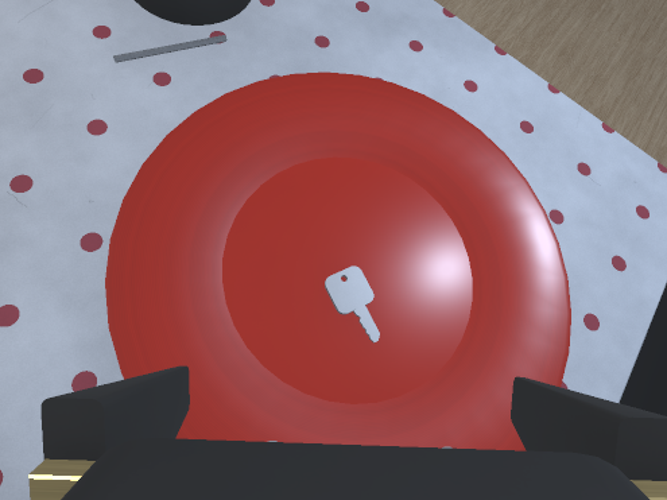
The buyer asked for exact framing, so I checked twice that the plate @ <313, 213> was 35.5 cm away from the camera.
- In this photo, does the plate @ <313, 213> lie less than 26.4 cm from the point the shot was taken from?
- No.
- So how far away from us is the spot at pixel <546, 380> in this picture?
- 32.5 cm.
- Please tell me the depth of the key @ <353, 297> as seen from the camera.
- 33.3 cm.
